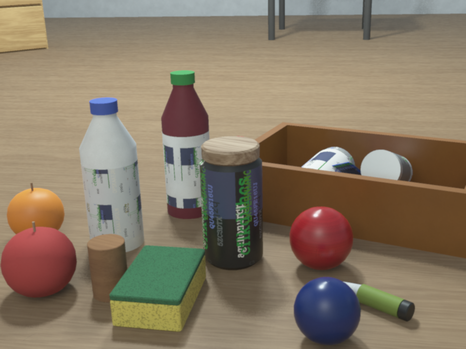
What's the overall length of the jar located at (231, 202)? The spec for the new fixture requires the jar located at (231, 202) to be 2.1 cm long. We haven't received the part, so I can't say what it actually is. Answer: approx. 14.2 cm
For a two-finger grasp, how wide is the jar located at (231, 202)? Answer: approx. 6.3 cm
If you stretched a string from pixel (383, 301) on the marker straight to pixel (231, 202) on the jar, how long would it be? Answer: approx. 17.5 cm
